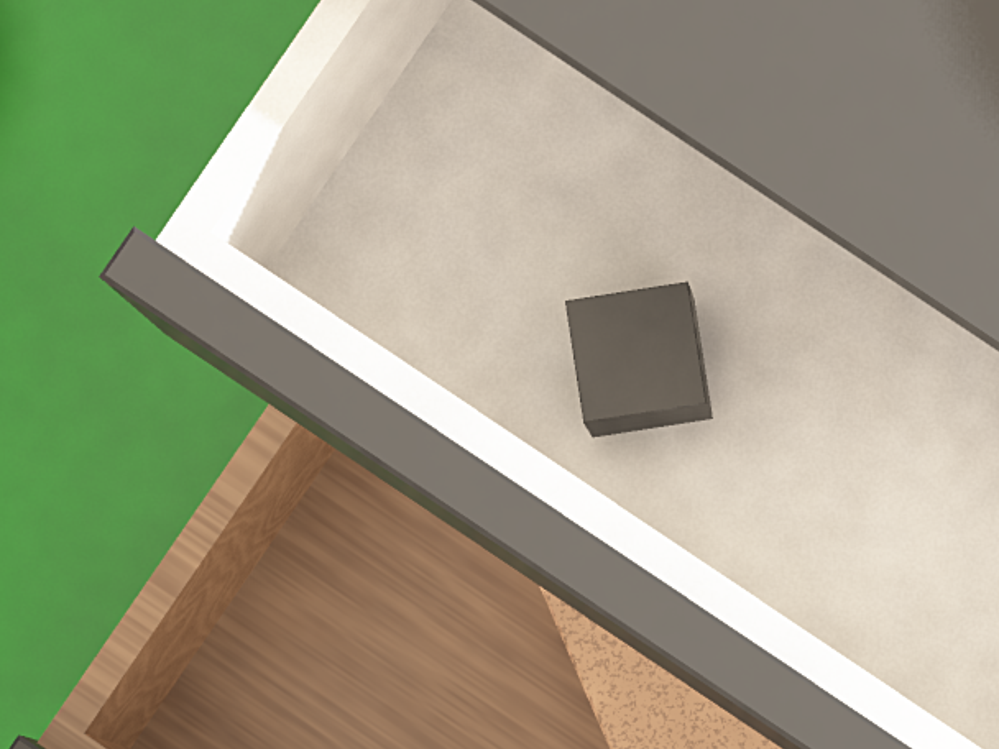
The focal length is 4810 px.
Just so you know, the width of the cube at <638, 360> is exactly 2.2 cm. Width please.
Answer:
2.2 cm
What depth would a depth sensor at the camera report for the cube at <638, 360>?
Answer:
82.5 cm
